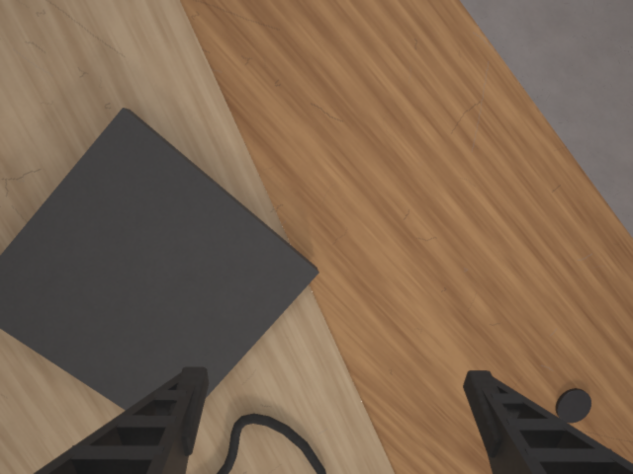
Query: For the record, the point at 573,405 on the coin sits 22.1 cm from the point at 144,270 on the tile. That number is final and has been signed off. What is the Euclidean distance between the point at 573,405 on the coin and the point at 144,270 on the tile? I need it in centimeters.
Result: 22.1 cm
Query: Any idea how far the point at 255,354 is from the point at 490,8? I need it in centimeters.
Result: 62.9 cm
